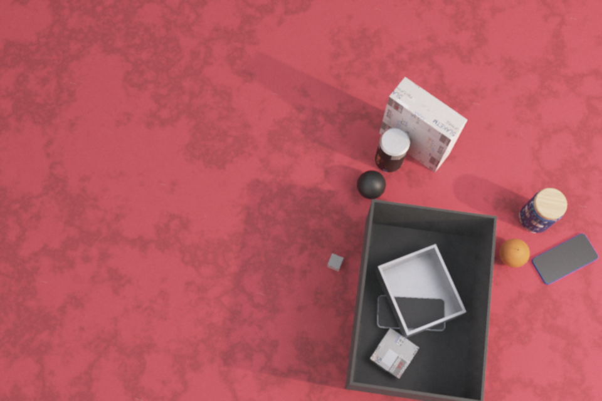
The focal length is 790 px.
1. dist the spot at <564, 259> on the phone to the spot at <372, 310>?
0.45 m
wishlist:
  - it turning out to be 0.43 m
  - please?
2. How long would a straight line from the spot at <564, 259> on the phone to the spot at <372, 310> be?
0.45 m
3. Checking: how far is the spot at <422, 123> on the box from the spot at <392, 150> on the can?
0.1 m
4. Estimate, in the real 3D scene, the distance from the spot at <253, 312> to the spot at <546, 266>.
0.66 m
